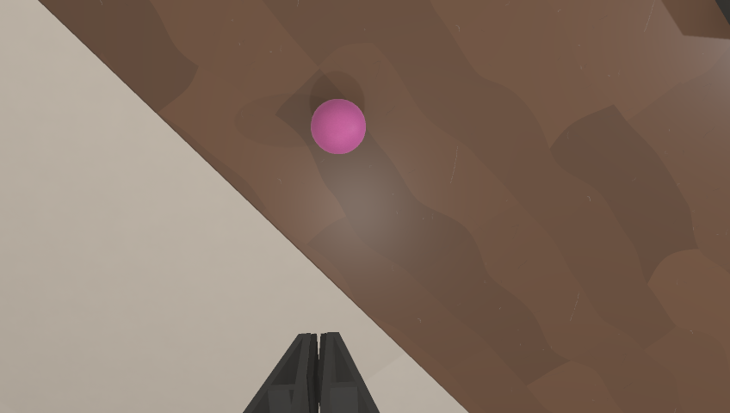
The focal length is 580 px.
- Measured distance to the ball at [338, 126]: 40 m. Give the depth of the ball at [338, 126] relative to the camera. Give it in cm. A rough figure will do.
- Roughly 40 cm. The 40 m figure must have the wrong number or unit.
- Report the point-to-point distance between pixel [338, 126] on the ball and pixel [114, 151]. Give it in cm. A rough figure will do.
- 114 cm
